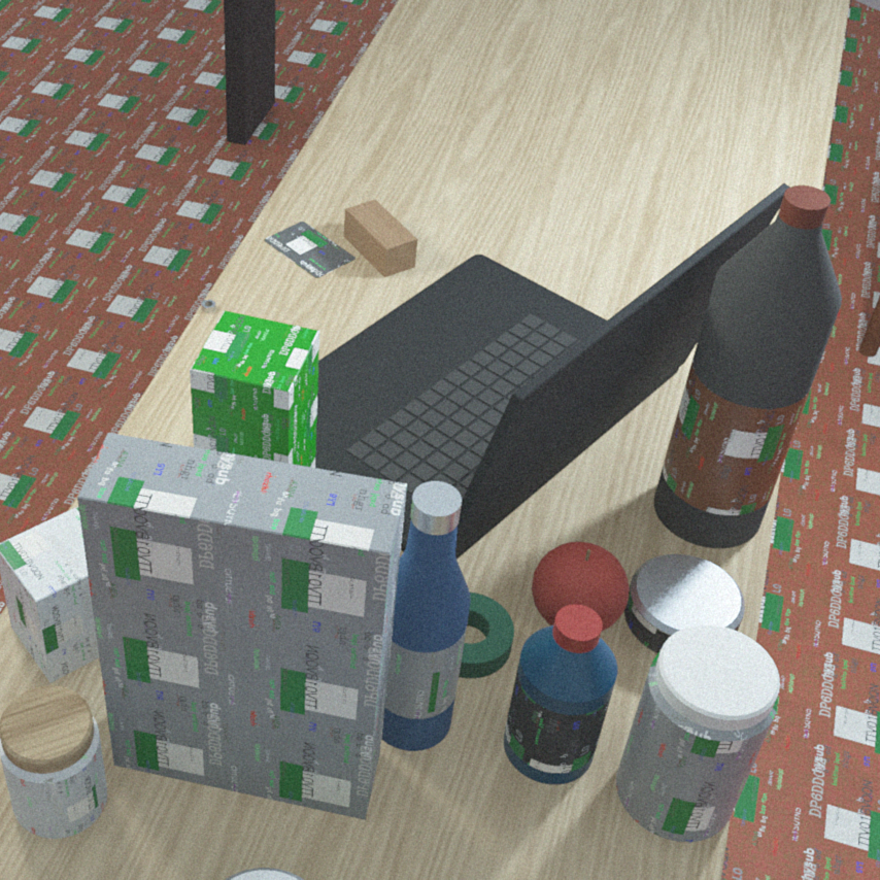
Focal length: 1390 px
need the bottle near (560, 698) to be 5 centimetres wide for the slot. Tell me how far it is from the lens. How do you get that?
True size ≈ 6.2 cm
Endpoints: (514, 682), (607, 705)
Size in the image = √((607 - 514)² + (705 - 682)²) = 96 px
Depth = focal length · true size / size in the image = 1390 · 6.2 / 96 = 89.8 cm
